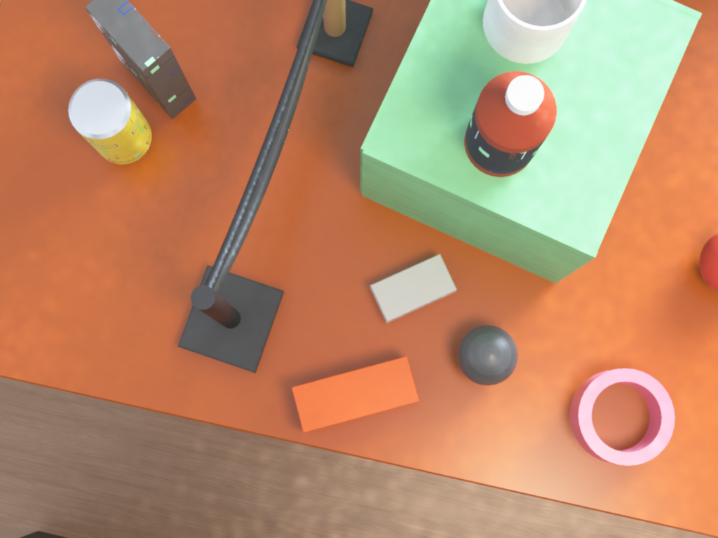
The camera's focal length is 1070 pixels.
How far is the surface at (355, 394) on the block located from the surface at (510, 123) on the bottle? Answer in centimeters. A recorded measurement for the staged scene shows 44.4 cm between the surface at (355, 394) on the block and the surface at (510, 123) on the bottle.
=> 44.4 cm
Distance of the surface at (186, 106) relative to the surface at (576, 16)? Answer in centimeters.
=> 56.2 cm
